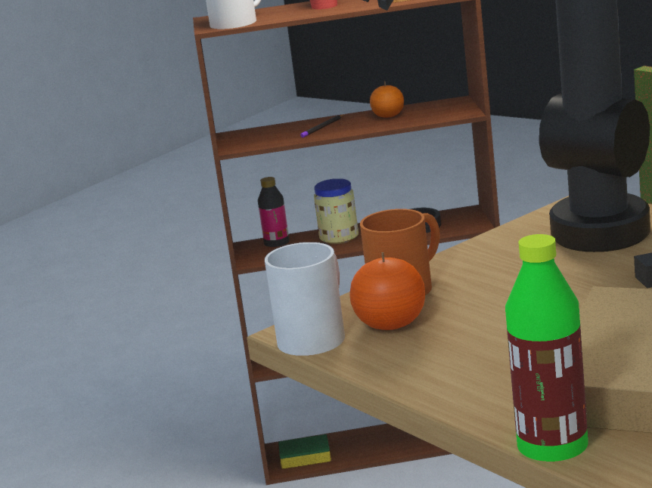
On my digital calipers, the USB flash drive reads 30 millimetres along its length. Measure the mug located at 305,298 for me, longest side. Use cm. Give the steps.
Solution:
Depth ≈ 145.5 cm
Edges: (298, 243), (315, 353)
Size in the image = √((315 − 298)² + (353 − 243)²) = 111 px
Focal length ≈ 1400 px
Physical size = depth × size in the image / focal length = 145.5 × 111 / 1400 = 11.5 cm
